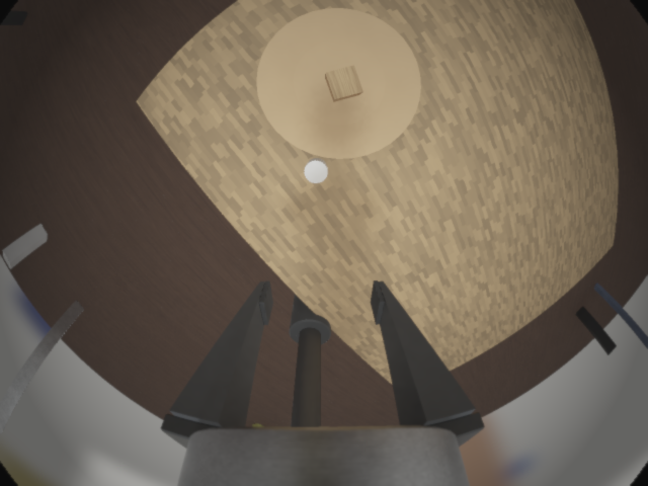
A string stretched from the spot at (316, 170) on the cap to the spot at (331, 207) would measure 74 millimetres.
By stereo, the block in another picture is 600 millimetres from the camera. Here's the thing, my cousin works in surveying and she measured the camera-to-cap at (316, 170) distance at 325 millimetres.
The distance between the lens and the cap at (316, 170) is 325 millimetres.
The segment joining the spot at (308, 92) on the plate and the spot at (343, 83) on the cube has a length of 61 millimetres.
